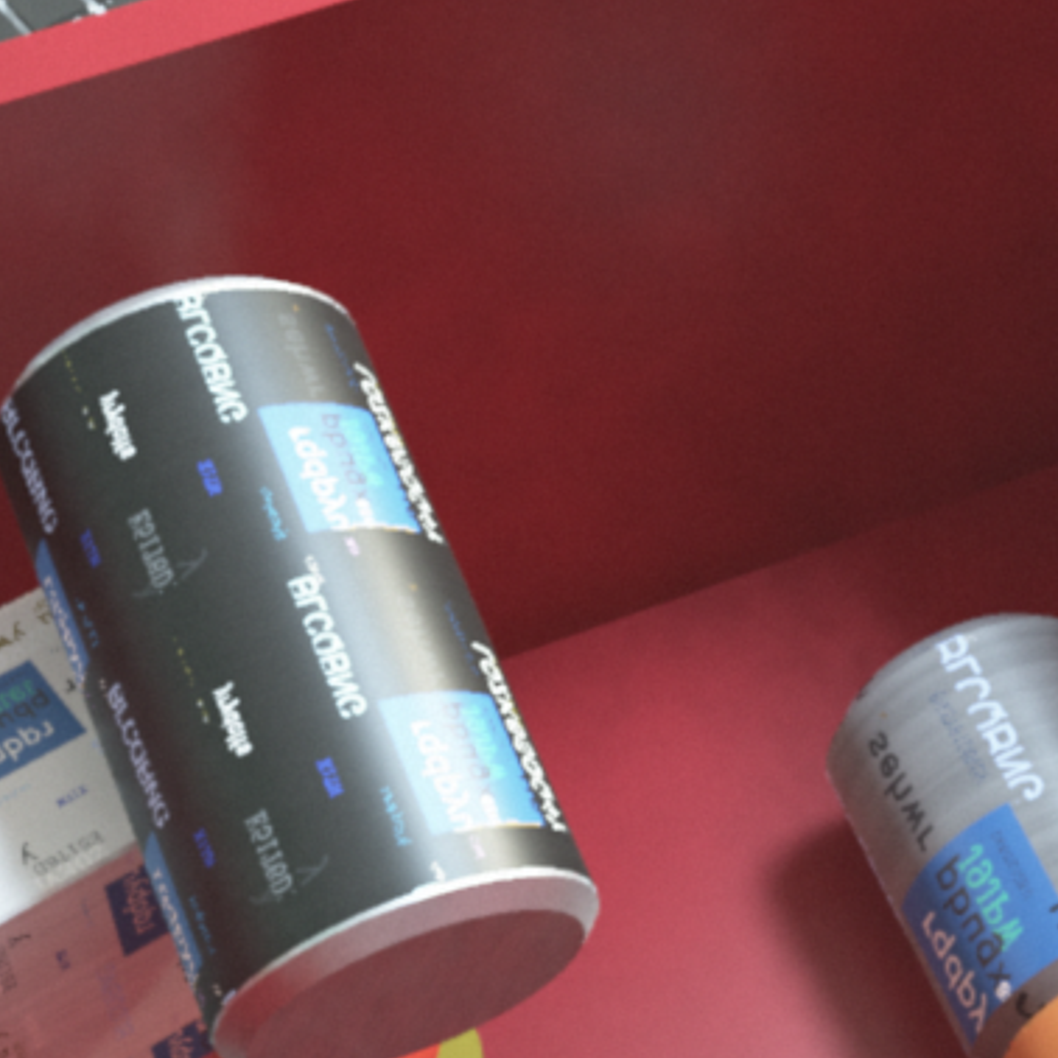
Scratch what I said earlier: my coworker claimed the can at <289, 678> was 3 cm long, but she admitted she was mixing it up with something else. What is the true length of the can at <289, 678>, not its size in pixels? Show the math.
Distance: about 49.6 cm
Endpoints: (151, 293), (433, 1045)
Apparent span = sqrt((433 - 151)^2 + (1045 - 293)^2) = 803 px
Focal length: about 3000 px
True span = distance * apparent span / focal length = 49.6 * 803 / 3000 = 13.3 cm
